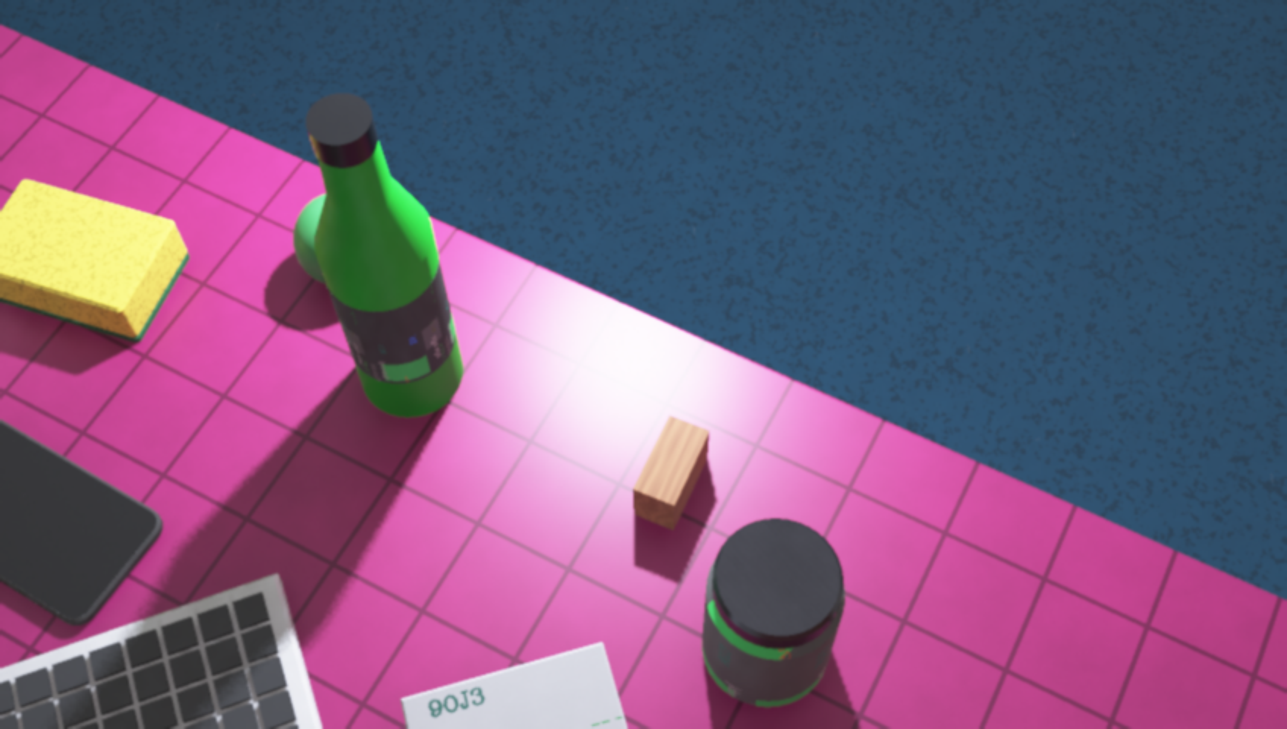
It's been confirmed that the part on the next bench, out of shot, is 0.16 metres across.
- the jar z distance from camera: 0.68 metres
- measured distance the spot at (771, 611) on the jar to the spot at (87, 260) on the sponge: 0.46 metres
